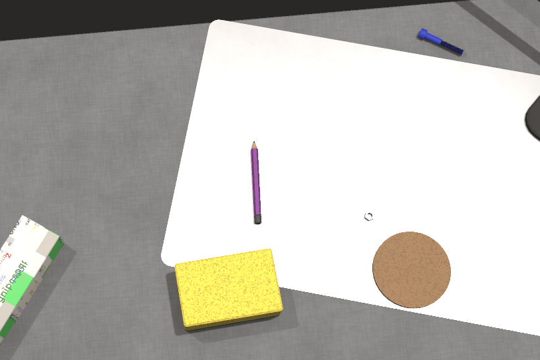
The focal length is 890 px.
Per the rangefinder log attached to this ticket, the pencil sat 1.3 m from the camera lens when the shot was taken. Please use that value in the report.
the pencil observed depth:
1.3 m
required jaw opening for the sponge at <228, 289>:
0.093 m
